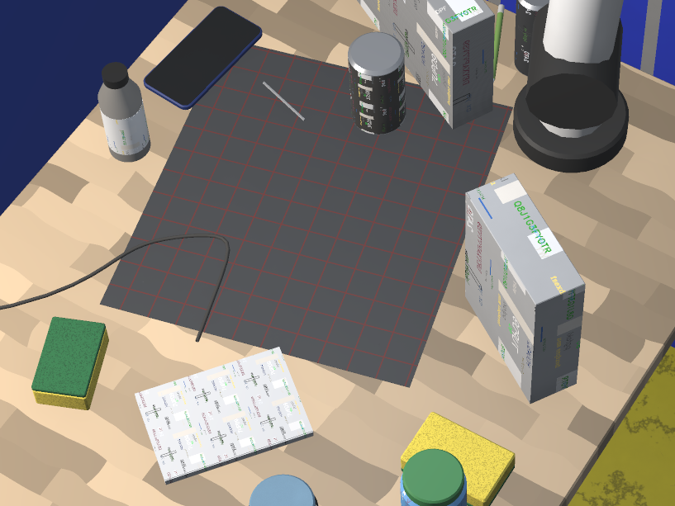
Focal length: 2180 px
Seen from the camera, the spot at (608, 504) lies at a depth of 3.23 metres.
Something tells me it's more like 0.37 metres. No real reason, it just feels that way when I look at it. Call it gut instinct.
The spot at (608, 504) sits 3.23 metres from the camera.
